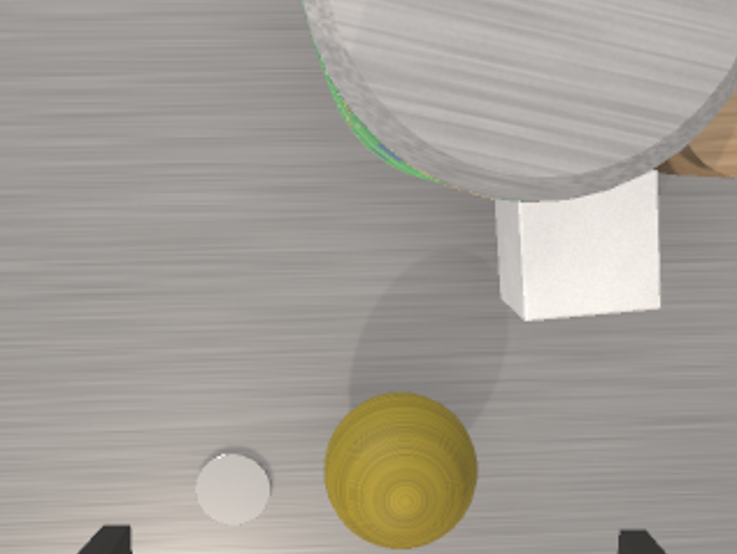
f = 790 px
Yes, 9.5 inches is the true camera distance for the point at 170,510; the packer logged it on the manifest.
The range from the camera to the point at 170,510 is 9.5 inches.
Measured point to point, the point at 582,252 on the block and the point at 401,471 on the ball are 2.8 inches apart.
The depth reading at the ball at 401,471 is 7.8 inches.
